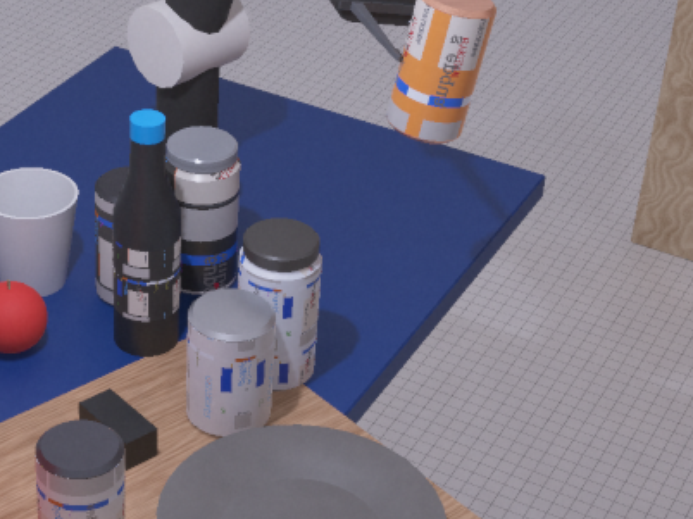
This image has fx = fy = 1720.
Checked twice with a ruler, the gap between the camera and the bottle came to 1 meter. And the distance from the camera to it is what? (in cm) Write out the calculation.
Distance = 100.0 cm (your figure)
There's nothing to calculate: the depth is 100.0 cm.
